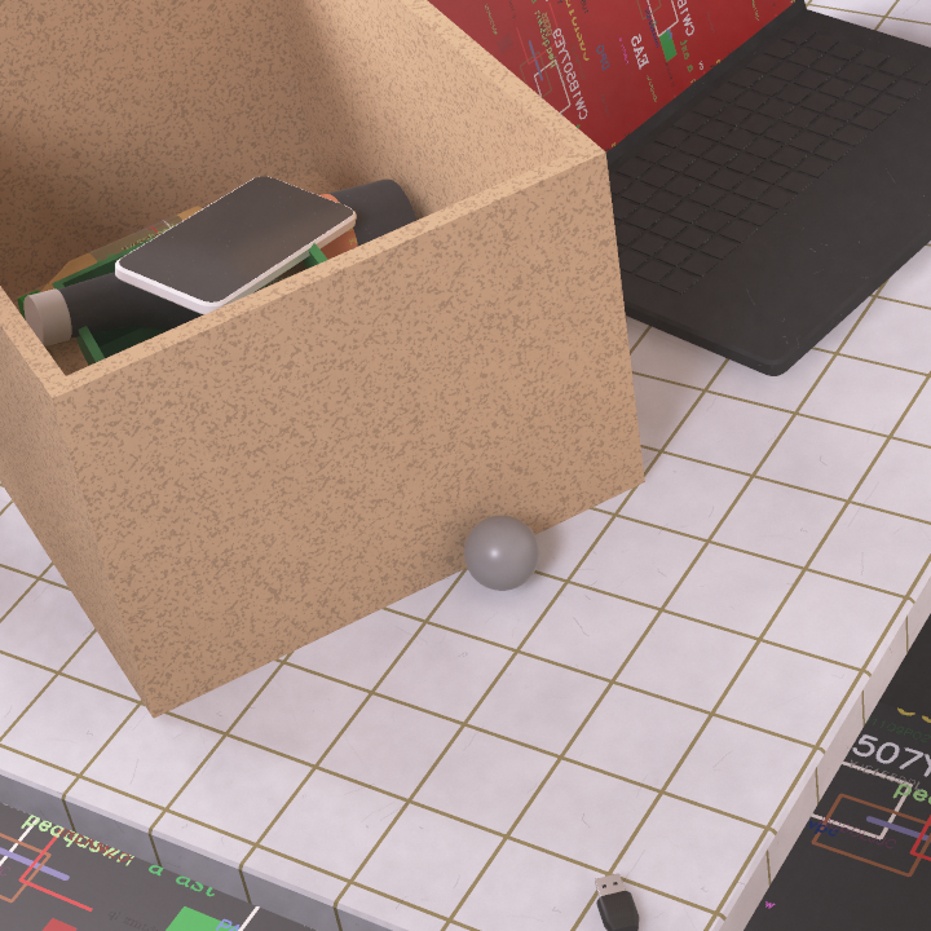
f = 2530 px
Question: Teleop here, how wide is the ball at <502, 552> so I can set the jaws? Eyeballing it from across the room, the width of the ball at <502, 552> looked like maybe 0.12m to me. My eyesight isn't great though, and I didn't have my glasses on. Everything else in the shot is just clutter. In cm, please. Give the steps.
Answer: Distance ≈ 132.1 cm
Edges: (464, 552), (538, 552)
Size in the image = 538 - 464 = 74 px
Physical size = distance · size in the image / focal length = 132.1 · 74 / 2530 = 3.9 cm
